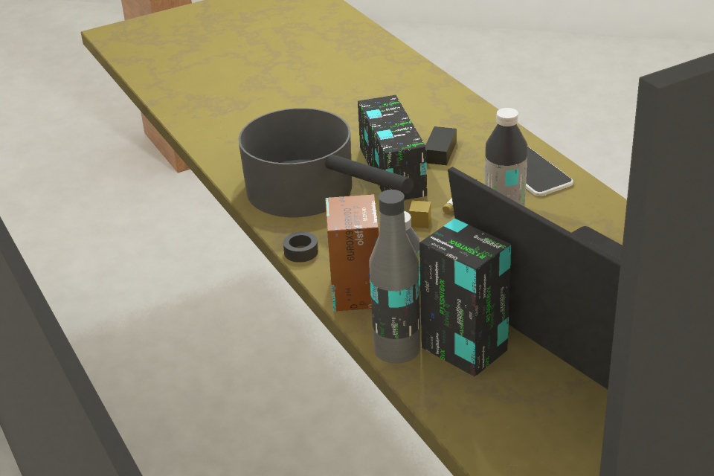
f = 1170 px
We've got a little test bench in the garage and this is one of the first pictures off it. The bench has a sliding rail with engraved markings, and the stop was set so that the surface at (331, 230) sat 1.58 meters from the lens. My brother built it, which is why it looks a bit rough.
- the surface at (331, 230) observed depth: 1.58 meters
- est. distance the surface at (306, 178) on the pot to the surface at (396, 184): 0.18 meters
